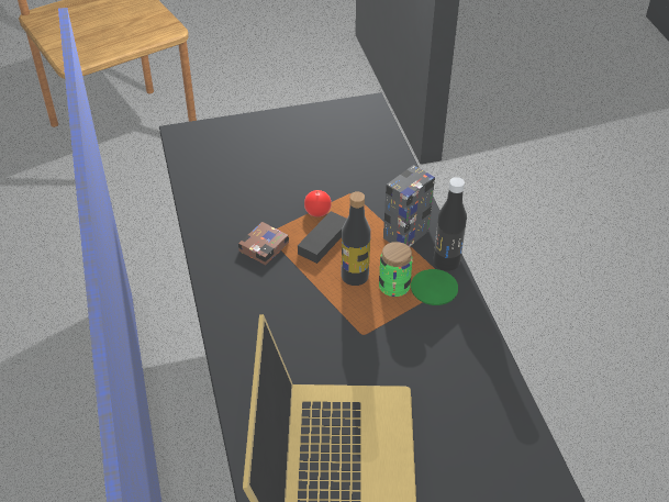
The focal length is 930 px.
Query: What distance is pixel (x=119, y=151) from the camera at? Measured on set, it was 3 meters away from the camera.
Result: 3 meters
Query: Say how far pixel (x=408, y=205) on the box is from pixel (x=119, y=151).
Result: 1.48 meters
